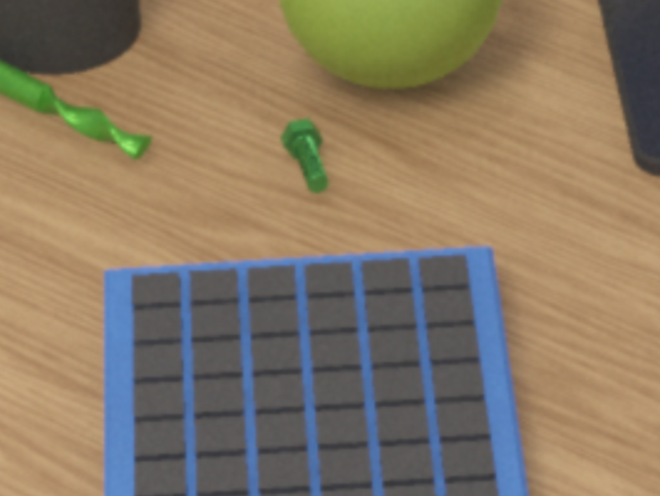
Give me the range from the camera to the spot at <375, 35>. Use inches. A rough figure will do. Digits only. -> 50
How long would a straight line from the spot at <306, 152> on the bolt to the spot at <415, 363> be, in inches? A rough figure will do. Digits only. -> 5
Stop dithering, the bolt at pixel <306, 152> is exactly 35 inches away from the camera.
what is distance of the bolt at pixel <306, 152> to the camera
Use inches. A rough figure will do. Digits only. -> 35
